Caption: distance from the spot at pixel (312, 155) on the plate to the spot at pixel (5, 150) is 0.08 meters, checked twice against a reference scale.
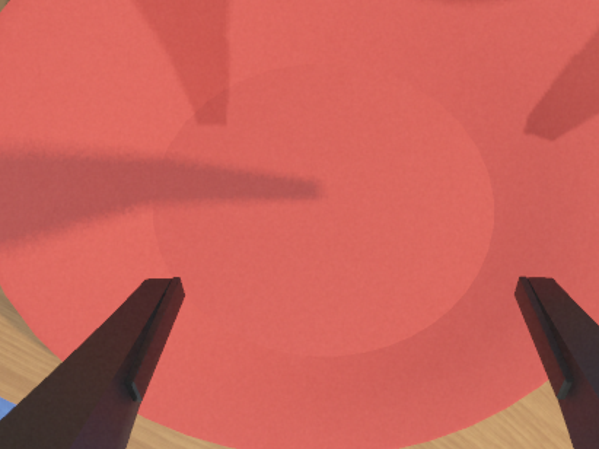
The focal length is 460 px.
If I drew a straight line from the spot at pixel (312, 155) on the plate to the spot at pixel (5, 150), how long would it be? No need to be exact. 0.08 meters
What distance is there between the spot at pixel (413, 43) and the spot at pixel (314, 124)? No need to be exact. 0.04 meters
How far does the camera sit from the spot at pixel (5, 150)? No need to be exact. 0.13 meters
